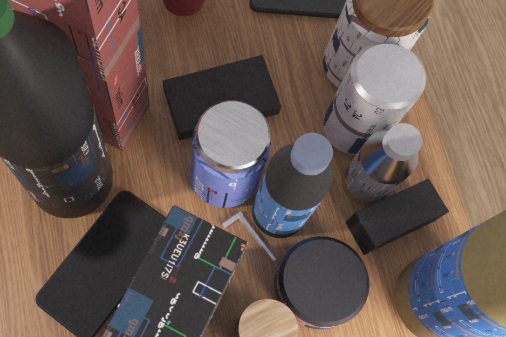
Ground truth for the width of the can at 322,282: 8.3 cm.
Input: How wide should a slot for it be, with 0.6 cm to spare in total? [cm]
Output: 8.9 cm.
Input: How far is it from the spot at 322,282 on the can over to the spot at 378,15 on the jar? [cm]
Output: 24.7 cm.
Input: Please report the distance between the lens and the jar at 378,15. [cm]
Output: 56.6 cm.
